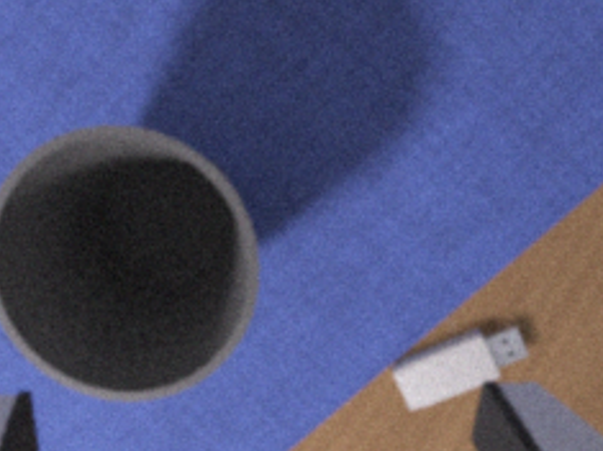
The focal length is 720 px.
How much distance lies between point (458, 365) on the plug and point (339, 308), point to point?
around 4.7 centimeters

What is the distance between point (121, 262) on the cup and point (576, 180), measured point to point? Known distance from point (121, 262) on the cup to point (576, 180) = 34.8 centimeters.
34.8 centimeters

